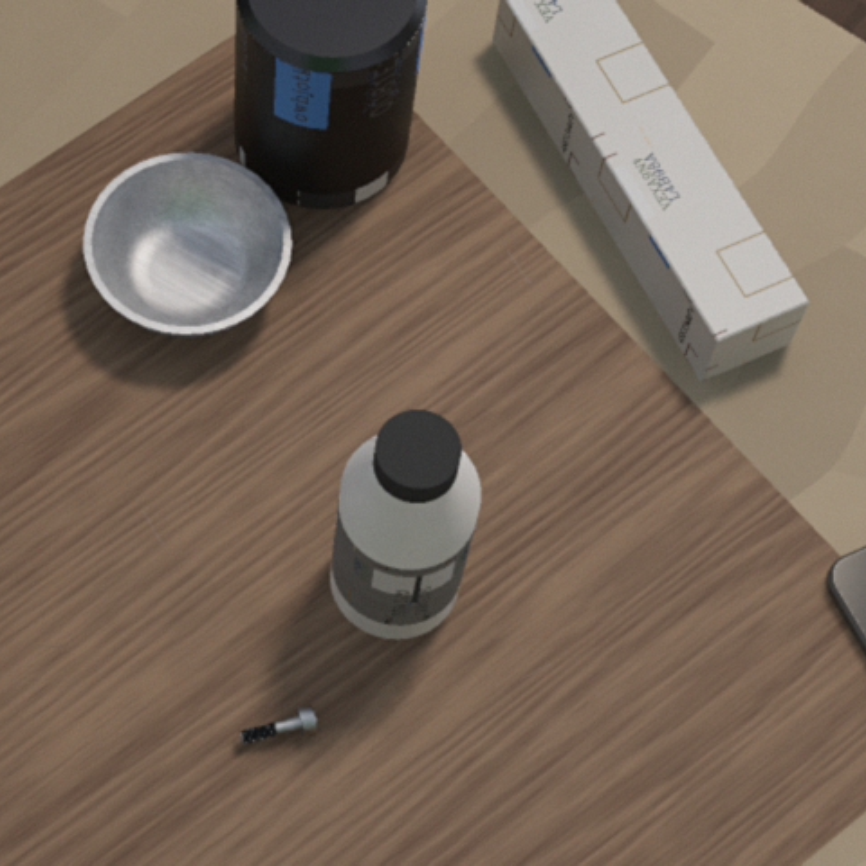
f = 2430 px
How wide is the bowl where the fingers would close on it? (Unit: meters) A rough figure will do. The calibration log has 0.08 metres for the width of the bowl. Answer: 0.08
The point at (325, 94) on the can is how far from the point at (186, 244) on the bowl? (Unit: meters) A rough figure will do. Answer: 0.1
